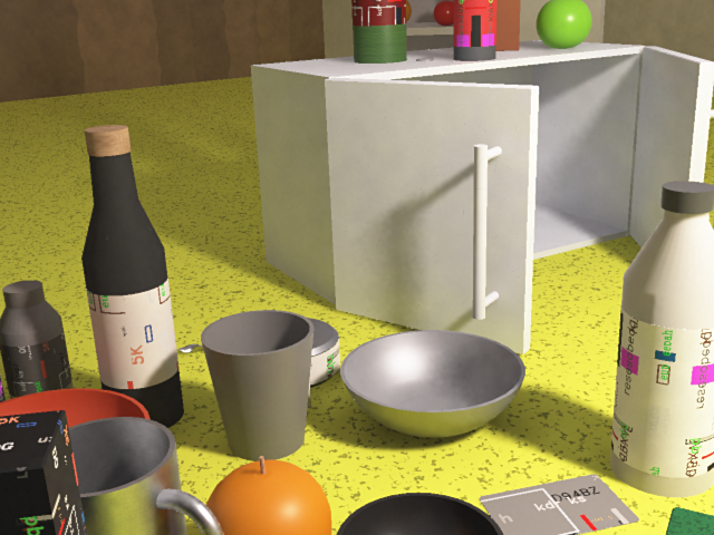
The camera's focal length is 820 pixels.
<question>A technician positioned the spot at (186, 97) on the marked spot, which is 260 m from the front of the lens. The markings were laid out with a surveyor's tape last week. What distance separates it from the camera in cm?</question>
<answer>Roughly 260.6 centimetres. The 260 m figure must have the wrong number or unit.</answer>
